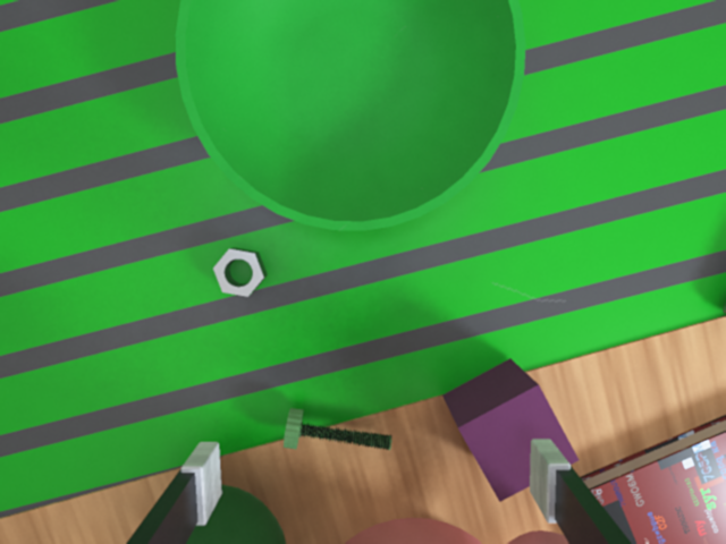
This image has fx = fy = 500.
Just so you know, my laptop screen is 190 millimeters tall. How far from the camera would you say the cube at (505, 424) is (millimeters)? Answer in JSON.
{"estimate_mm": 167}
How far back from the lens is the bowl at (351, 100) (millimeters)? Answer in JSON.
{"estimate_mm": 180}
